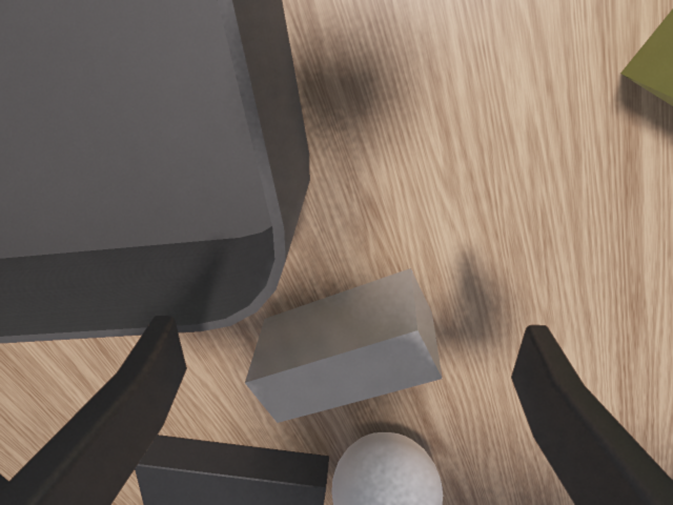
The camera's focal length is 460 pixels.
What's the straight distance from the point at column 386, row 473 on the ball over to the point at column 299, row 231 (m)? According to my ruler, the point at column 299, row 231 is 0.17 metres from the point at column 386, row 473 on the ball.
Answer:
It comes to 0.17 metres.
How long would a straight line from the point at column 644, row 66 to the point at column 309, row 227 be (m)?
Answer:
0.17 metres
